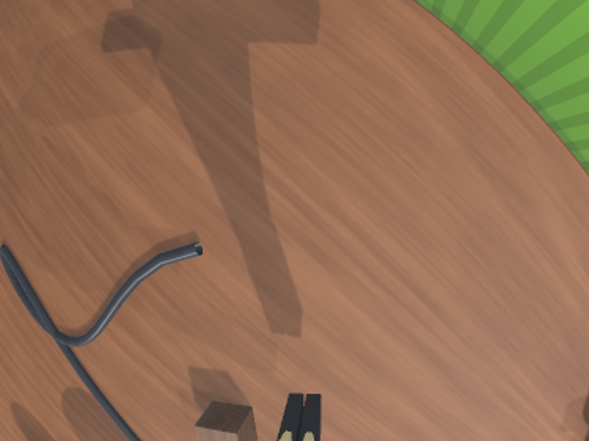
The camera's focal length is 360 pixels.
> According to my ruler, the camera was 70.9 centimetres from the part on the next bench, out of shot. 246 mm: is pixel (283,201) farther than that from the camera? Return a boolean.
false
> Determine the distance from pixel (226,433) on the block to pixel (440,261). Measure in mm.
132 mm
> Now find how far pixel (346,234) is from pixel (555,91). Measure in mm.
512 mm
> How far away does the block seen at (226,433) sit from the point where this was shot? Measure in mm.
153 mm
